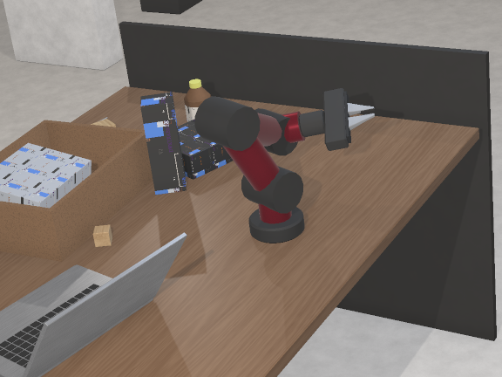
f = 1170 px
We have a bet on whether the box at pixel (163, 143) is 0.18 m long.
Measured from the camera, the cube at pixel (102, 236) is 2.47 m away.
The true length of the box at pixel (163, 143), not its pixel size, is 0.23 m.
